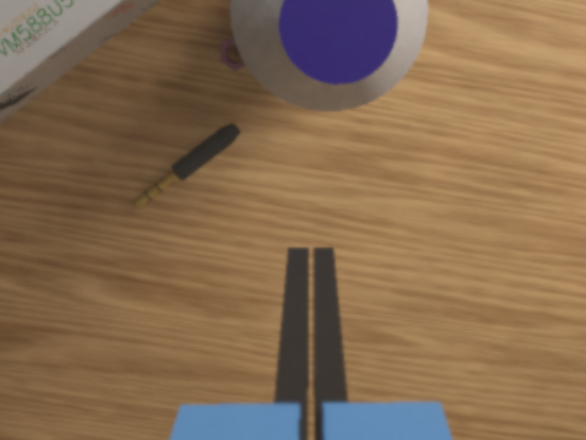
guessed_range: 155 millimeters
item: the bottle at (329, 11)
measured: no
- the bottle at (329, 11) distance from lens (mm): 178
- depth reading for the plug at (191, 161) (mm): 397
